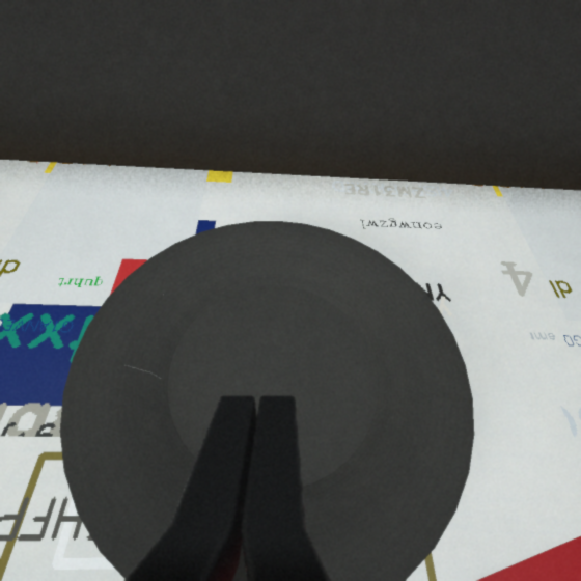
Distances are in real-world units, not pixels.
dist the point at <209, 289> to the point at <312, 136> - 15.1 cm
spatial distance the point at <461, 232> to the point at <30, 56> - 28.4 cm
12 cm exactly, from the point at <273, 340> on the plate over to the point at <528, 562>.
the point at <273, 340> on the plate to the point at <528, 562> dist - 12 cm
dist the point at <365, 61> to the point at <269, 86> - 6 cm
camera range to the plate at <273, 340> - 15.3 cm
